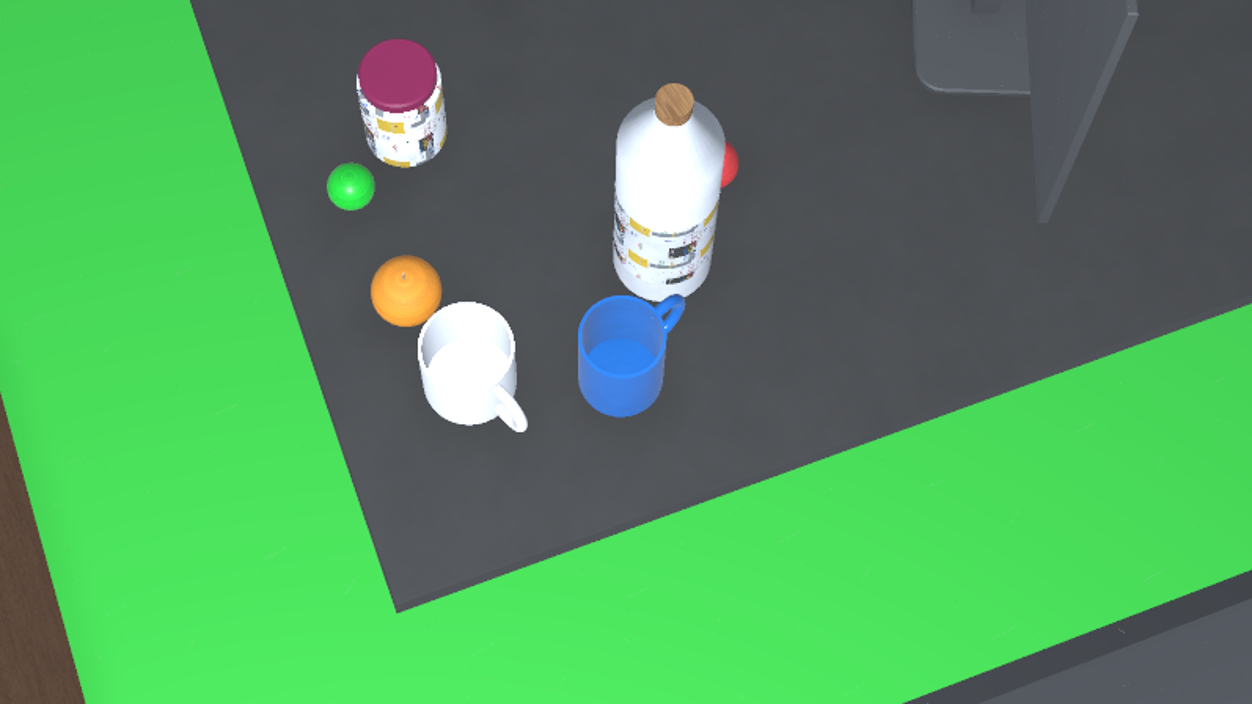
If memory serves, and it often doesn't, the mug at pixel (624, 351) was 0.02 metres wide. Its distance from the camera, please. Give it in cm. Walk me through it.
True size ≈ 7.6 cm
Opposite edges: (578, 355), (665, 355)
Size in the image = 665 - 578 = 87 px
Focal length ≈ 2360 px
Depth = focal length · true size / size in the image = 2360 · 7.6 / 87 = 206.2 cm
